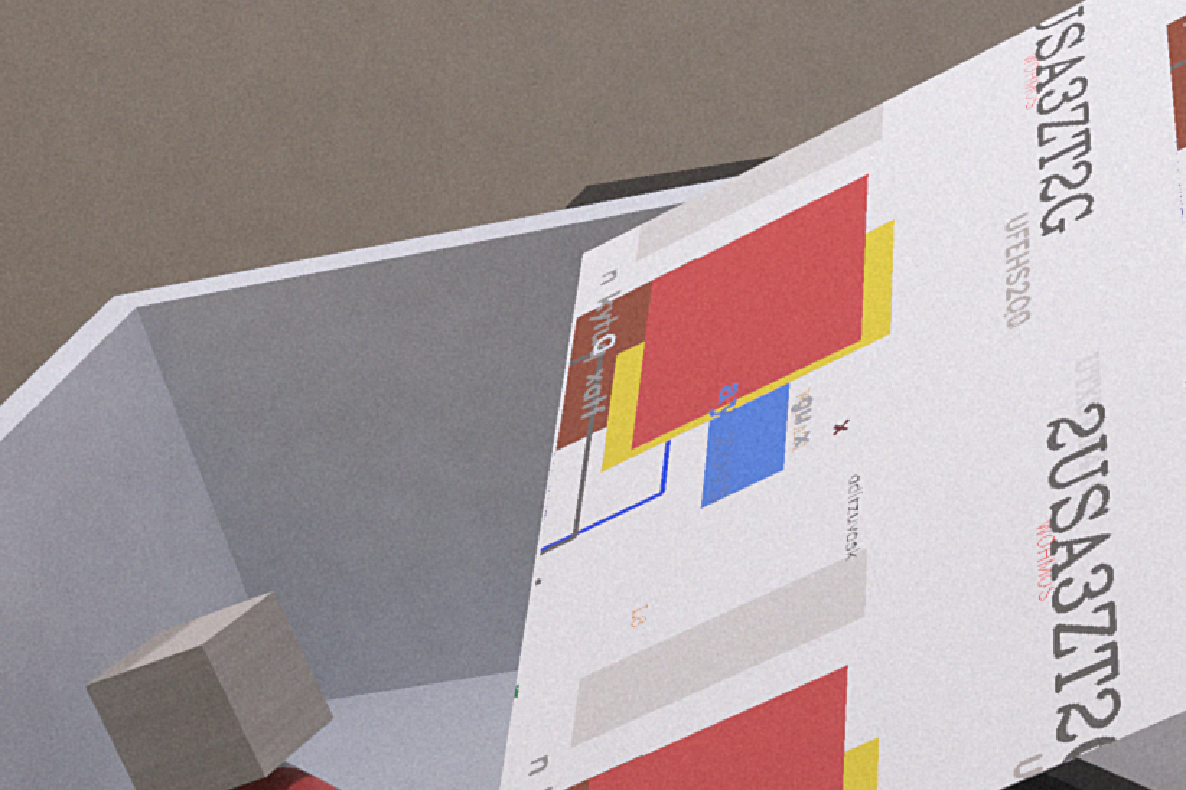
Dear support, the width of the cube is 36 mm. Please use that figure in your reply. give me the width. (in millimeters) 36 mm.
